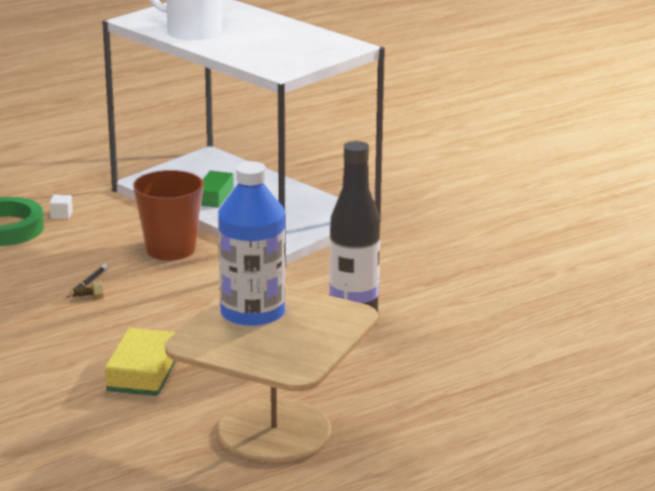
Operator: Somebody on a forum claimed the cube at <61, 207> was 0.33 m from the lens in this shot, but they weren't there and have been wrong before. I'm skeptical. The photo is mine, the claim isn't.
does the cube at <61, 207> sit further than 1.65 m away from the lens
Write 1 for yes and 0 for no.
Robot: 1
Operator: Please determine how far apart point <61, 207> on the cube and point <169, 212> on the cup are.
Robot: They're about 0.22 m apart.
